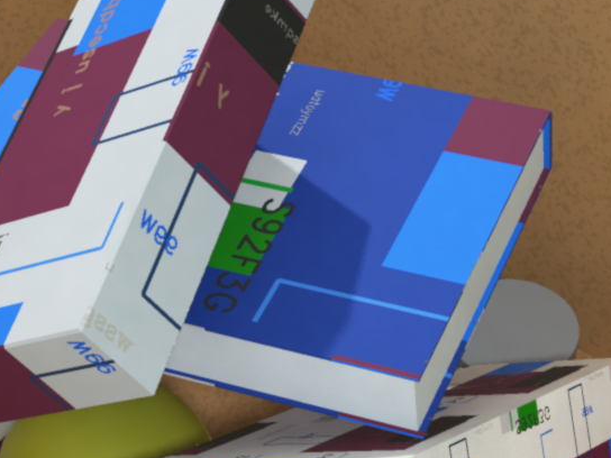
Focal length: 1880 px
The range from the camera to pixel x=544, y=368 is 600 mm.
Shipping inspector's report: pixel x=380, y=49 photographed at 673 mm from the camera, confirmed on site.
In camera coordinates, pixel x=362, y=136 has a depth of 572 mm.
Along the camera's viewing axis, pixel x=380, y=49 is 673 mm out.
